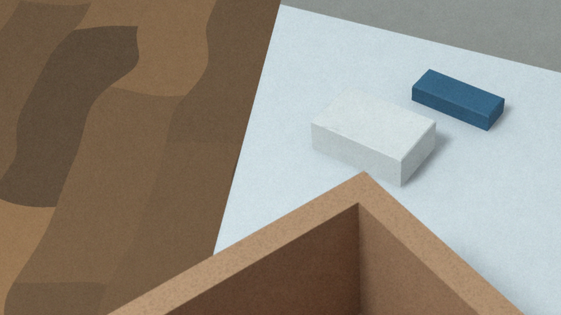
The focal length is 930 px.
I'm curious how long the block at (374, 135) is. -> 2.4 in
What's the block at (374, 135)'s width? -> 1.5 in
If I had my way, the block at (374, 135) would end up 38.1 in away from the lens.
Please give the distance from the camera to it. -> 18.5 in
